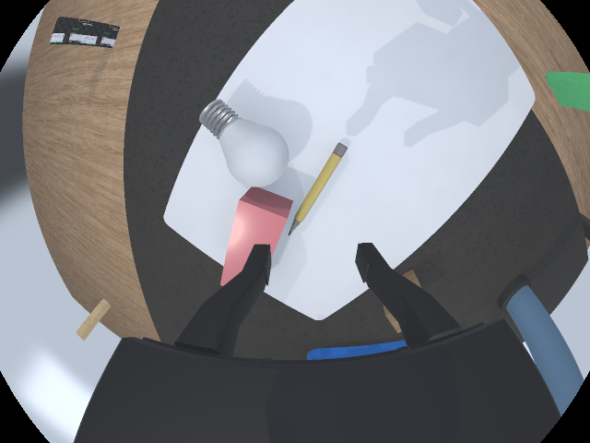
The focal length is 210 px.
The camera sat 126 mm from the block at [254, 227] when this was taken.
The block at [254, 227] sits 126 mm from the camera.
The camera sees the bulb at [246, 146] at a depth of 97 mm.
